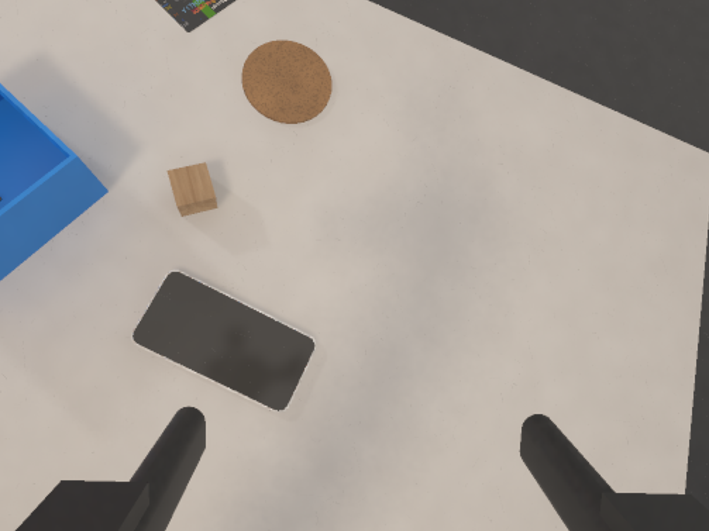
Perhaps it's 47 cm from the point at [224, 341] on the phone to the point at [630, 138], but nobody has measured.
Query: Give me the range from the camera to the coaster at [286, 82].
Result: around 45.6 cm
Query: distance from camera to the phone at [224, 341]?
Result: around 39.7 cm
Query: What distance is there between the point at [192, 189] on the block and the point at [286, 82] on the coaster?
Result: around 16.3 cm
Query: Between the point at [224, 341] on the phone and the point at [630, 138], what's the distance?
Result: around 54.6 cm
